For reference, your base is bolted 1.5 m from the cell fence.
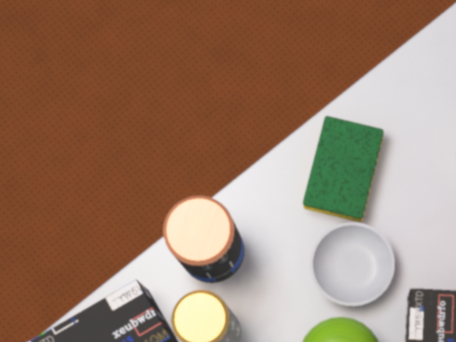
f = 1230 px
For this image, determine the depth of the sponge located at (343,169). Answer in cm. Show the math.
Physical size ~ 6.3 cm
Edges: (313, 161), (373, 176)
Apparent size = sqrt((373 - 313)**2 + (176 - 161)**2) = 62 px
Distance = focal length * physical size / apparent size = 1230 * 6.3 / 62 = 125.0 cm
